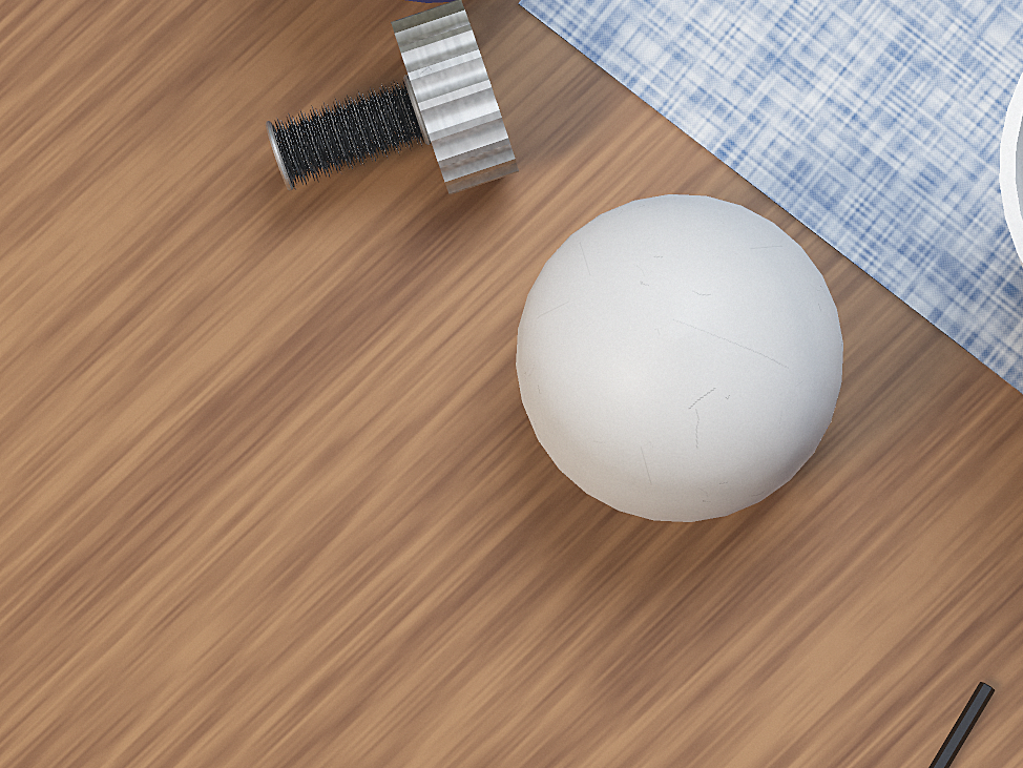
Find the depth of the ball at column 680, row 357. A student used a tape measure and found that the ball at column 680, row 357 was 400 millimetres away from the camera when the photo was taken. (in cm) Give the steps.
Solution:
Depth = 40.0 cm (your figure)
Answer: 40.0 cm
